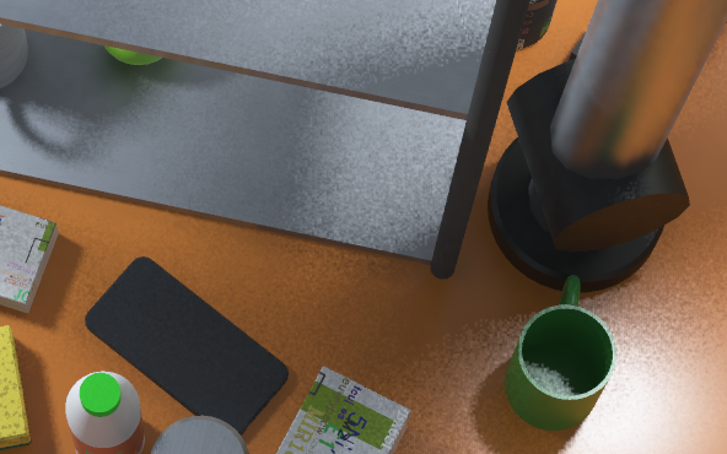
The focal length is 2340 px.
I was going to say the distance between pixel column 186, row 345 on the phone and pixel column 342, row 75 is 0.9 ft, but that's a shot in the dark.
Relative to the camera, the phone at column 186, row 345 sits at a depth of 6 ft.
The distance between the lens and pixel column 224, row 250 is 6.2 ft.
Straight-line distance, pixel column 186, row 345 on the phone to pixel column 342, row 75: 1.1 ft.
